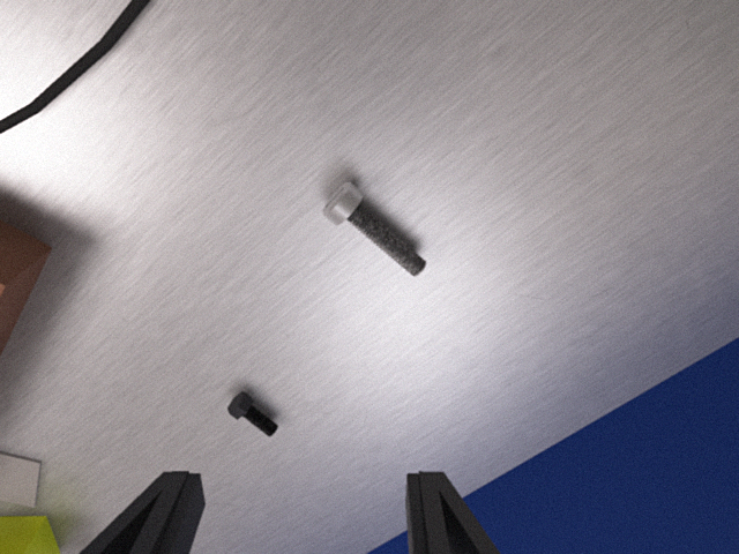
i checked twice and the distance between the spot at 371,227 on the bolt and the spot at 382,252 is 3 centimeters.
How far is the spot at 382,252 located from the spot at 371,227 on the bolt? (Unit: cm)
3 centimeters.

